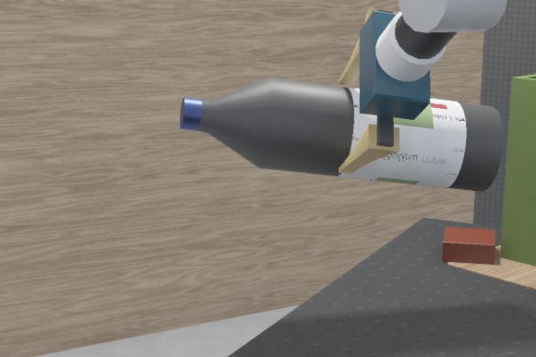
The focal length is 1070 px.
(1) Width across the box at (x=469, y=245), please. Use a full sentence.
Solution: The span of the box at (x=469, y=245) from edge to edge is 2.4 inches.
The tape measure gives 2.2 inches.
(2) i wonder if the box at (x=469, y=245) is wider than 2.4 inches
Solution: no
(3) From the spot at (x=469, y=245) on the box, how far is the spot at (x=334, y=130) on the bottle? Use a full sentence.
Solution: As the crow flies, the spot at (x=469, y=245) on the box to the spot at (x=334, y=130) on the bottle is 11.7 inches.
